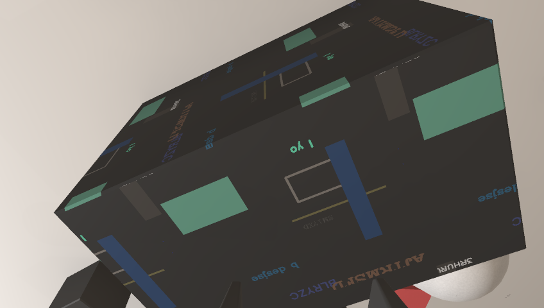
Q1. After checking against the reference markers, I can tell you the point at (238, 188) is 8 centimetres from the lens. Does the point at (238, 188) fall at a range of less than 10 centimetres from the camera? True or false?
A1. true

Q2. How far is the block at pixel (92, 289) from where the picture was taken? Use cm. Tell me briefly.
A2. The depth at the block at pixel (92, 289) is 17 centimetres.

